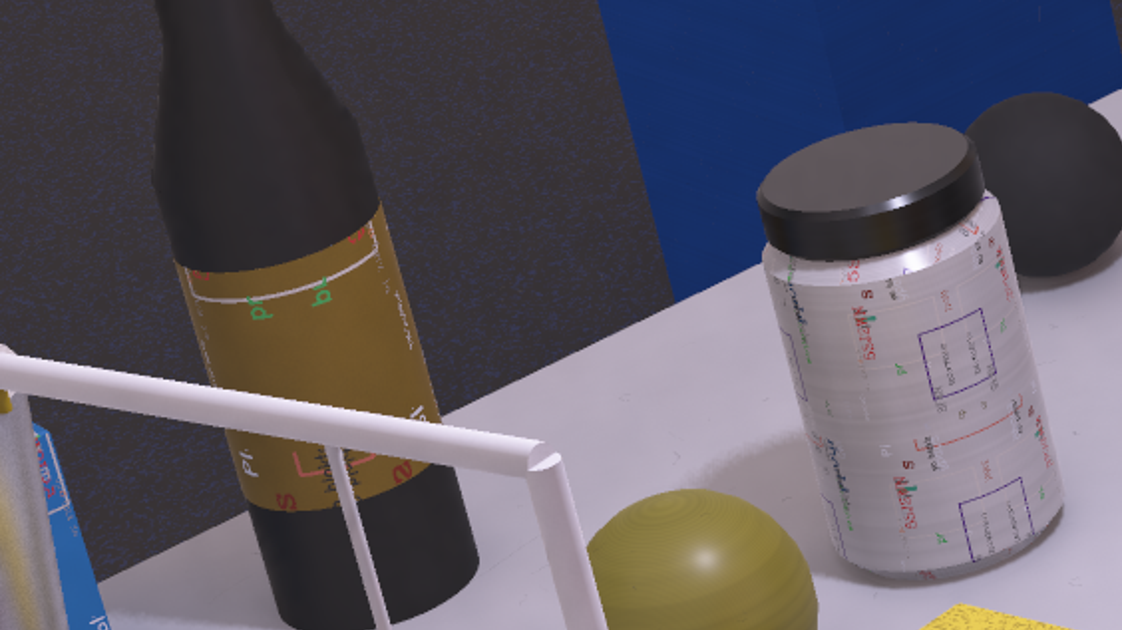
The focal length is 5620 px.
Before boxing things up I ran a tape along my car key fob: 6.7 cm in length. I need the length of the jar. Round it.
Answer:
Along its longest axis, the jar measures 12 cm.
